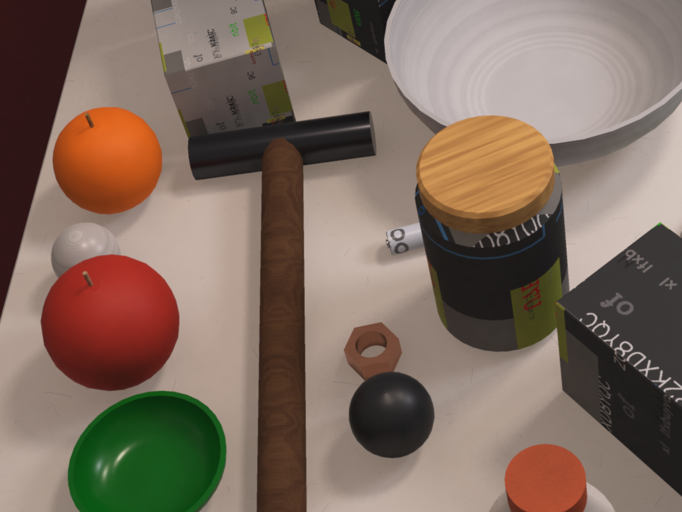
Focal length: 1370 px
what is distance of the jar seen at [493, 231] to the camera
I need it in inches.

About 25.2 inches

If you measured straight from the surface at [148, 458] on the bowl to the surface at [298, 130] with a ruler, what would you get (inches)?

About 8.6 inches

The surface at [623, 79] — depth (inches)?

About 32.2 inches

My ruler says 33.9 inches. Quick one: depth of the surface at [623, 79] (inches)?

33.9 inches

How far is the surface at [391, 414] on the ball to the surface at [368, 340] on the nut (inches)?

About 3.2 inches

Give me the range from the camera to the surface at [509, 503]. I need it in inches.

About 21.3 inches

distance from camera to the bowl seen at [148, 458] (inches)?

About 29.5 inches

